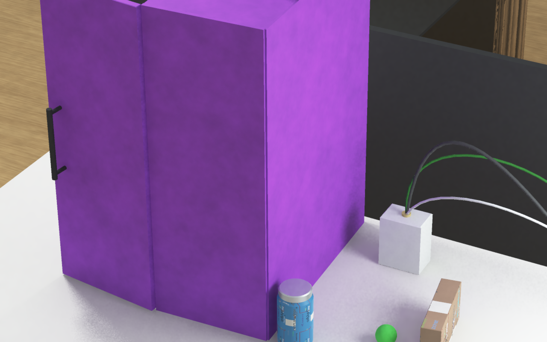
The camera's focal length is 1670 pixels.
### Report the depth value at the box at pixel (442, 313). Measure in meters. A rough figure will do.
The camera sees the box at pixel (442, 313) at a depth of 3 m.

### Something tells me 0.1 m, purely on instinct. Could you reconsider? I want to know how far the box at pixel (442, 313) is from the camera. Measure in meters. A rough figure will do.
In camera coordinates, the box at pixel (442, 313) has a depth of 3 m.

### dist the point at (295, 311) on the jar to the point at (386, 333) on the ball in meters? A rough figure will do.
A straight line from the point at (295, 311) on the jar to the point at (386, 333) on the ball would be 0.2 m long.

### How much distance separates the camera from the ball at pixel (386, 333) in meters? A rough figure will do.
Seen from the camera, the ball at pixel (386, 333) lies at a depth of 3 m.

